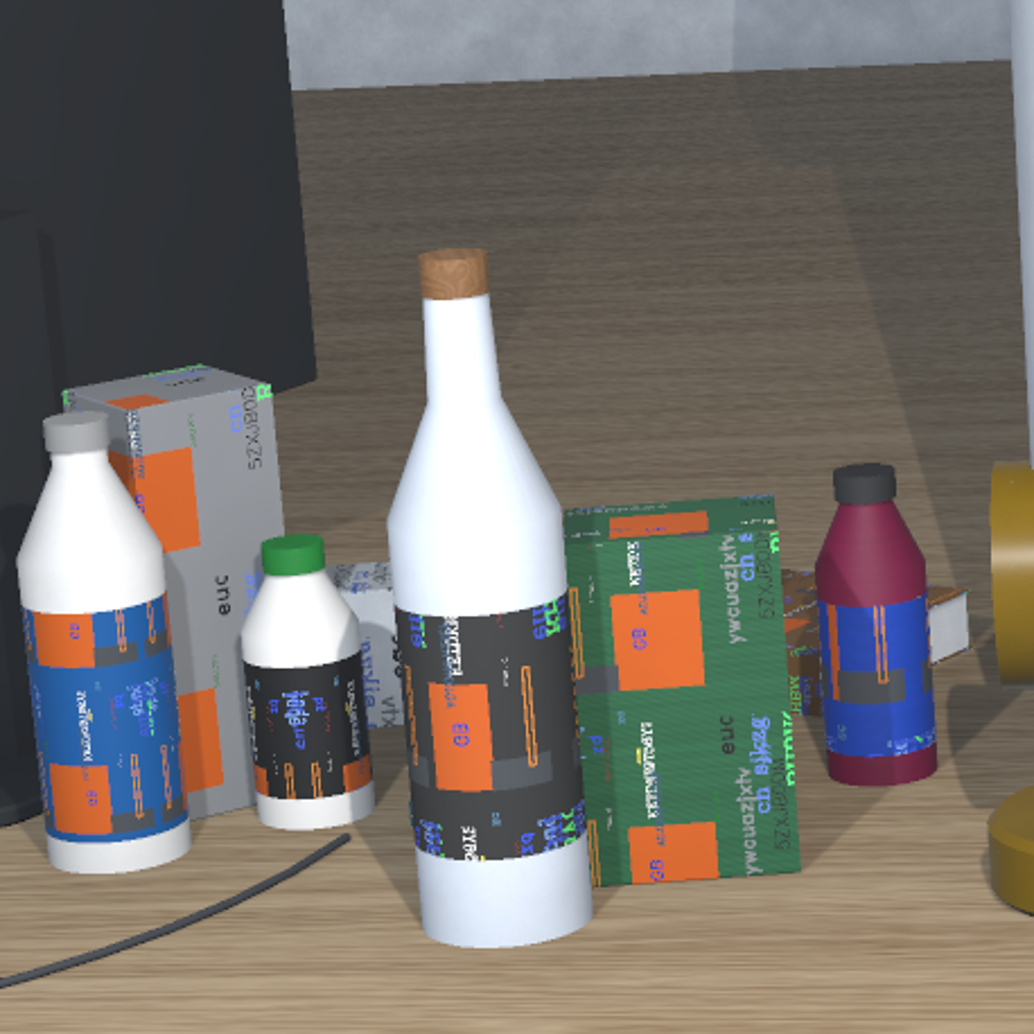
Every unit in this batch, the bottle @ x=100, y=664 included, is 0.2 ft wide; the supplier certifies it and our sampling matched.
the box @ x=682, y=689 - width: 0.3 ft
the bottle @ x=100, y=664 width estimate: 0.2 ft
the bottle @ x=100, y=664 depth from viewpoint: 6.5 ft
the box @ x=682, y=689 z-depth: 6.3 ft
